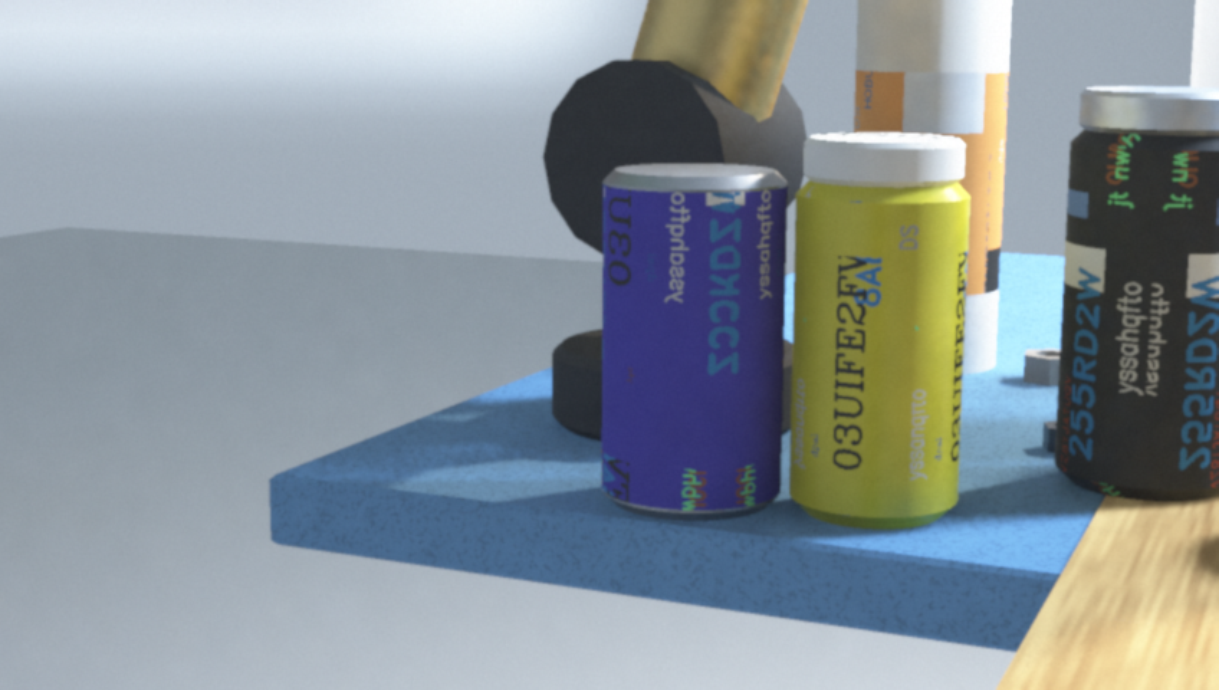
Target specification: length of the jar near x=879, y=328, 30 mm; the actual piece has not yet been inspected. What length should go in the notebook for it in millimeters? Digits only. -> 136
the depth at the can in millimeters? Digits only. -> 627
